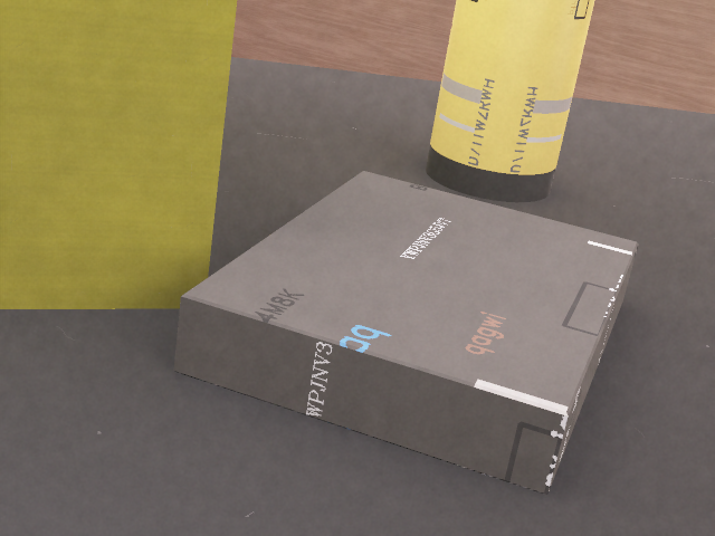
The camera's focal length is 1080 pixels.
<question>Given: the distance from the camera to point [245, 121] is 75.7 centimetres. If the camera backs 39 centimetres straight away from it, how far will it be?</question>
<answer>114.7 centimetres</answer>
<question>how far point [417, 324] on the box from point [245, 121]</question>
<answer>37.8 centimetres</answer>
